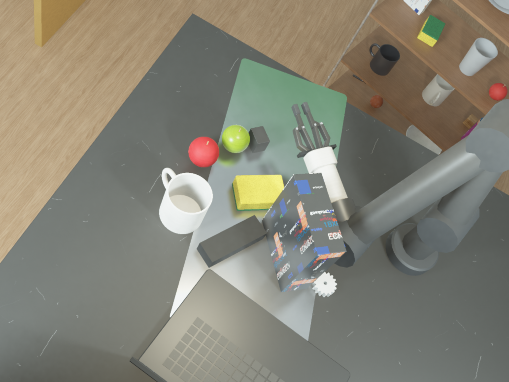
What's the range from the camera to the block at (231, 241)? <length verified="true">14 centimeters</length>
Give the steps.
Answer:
True size = 14.0 cm, as given
Edges: (201, 256), (261, 224)
Size in the image = √((261 − 201)² + (256 − 224)²) = 68 px
Focal length ≈ 630 px
Distance from the camera = focal length × true size ÷ size in the image = 630 × 14.0 ÷ 68 = 129.7 cm
